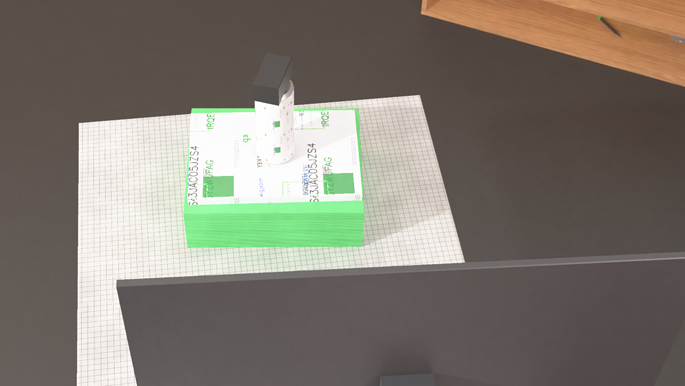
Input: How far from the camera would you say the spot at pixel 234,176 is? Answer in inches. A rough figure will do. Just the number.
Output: 62
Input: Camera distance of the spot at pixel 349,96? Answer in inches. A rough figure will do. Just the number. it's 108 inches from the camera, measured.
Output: 108
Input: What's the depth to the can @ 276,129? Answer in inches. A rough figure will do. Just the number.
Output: 58
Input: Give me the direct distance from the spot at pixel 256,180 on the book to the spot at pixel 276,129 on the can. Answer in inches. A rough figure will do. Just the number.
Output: 3
